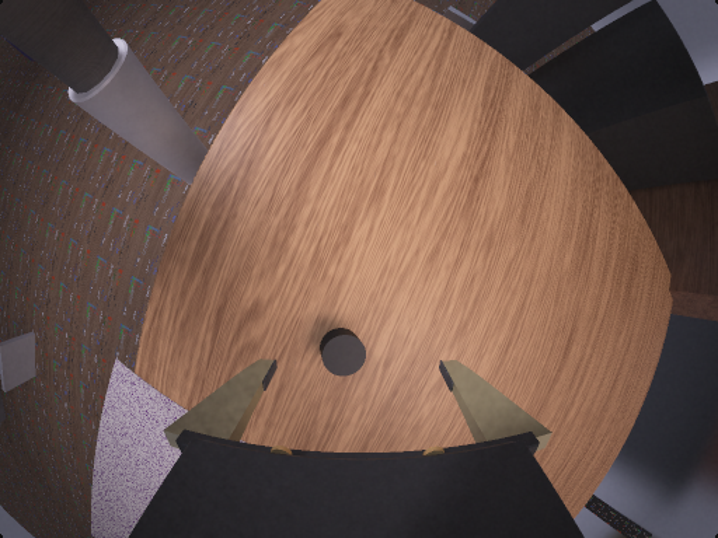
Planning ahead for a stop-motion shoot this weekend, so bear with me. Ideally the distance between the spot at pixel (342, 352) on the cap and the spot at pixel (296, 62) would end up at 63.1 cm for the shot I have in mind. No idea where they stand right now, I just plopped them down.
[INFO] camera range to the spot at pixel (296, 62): 21.8 cm.
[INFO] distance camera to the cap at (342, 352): 21.8 cm.
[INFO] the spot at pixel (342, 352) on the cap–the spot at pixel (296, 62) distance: 27.8 cm.
